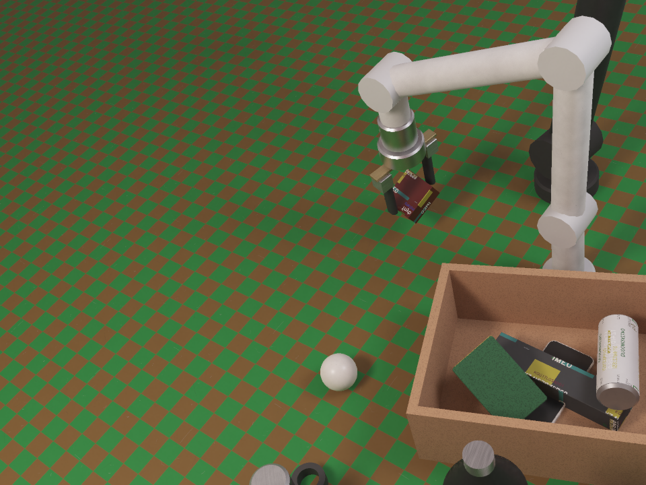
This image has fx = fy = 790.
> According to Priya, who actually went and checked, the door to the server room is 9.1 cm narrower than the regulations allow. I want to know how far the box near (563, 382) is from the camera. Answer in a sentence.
It's 108.8 cm away.
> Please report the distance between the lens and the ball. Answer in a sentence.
It's about 117.2 cm away.
